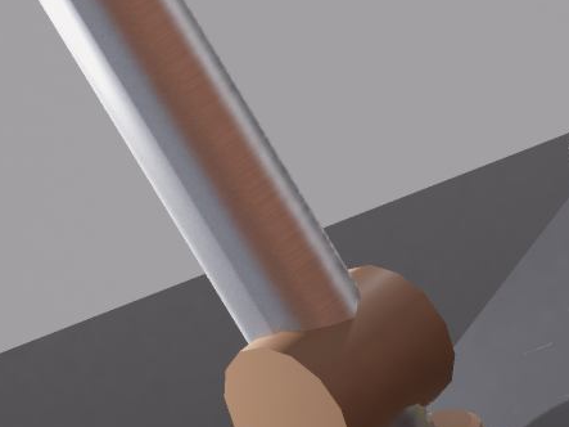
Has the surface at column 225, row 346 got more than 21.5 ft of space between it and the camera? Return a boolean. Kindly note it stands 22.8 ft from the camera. True
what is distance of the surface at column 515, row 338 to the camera 6.4 ft.
